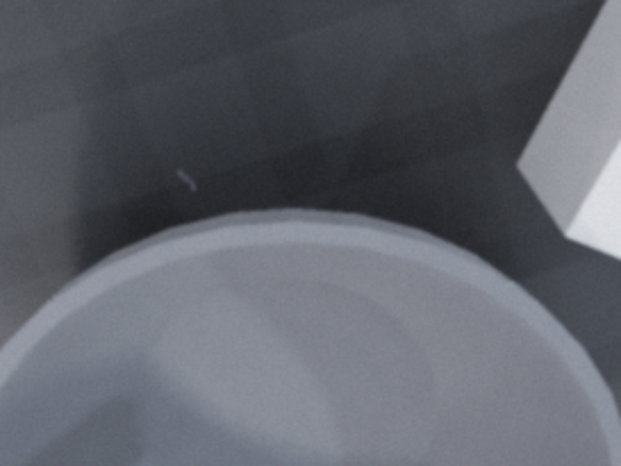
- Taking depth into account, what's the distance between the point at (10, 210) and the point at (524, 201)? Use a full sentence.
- A straight line from the point at (10, 210) to the point at (524, 201) would be 9.3 centimetres long.
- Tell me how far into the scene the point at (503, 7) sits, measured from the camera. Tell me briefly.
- The point at (503, 7) is at a depth of 16.6 centimetres.
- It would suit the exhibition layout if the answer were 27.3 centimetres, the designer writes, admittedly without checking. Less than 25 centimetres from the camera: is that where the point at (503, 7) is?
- Yep.
